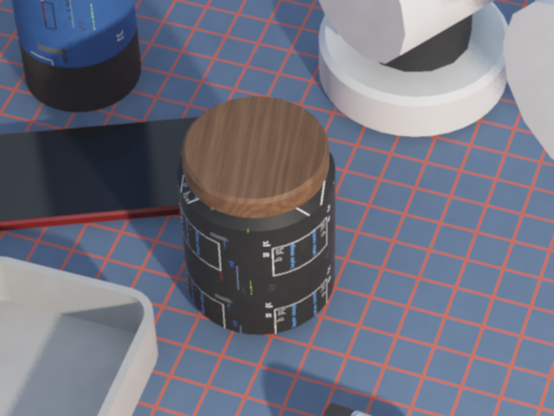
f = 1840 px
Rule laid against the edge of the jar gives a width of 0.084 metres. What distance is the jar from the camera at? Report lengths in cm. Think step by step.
Actual size ≈ 8.4 cm (as stated)
Edge pixels: (181, 215), (334, 215)
Size in pixels = 334 - 181 = 153 px
Depth = focal length × actual size / size in pixels = 1840 × 8.4 / 153 = 101.0 cm
